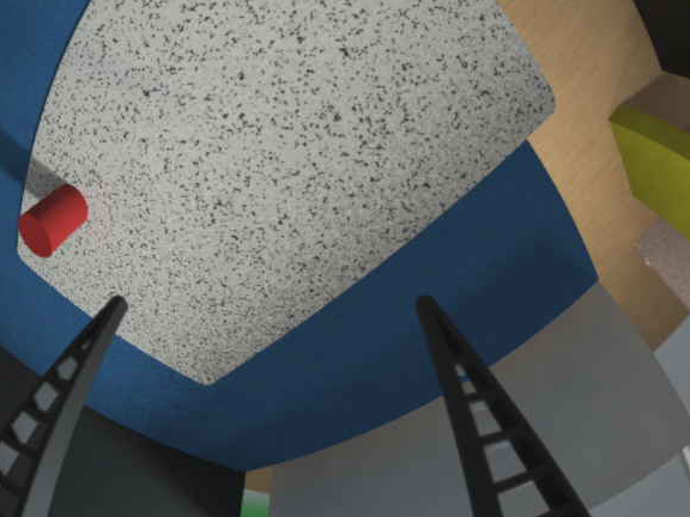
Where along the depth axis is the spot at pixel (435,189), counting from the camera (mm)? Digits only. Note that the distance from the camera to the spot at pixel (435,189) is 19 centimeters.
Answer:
190
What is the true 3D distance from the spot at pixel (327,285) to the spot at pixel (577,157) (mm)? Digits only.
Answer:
1272
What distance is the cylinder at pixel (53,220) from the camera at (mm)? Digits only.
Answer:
140
